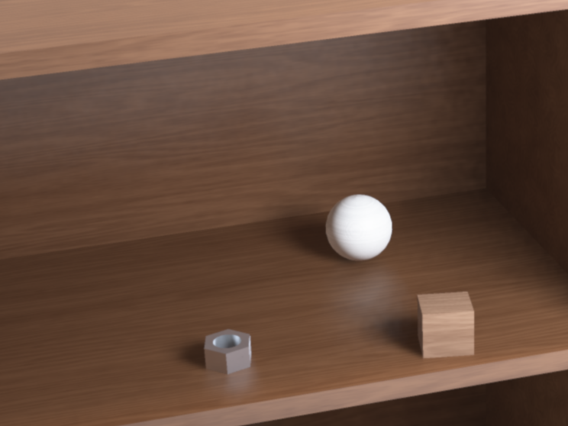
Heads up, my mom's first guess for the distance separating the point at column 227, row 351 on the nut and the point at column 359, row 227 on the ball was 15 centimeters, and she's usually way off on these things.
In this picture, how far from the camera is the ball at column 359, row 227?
116.5 centimeters
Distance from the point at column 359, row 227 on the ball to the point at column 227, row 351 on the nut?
18.6 centimeters
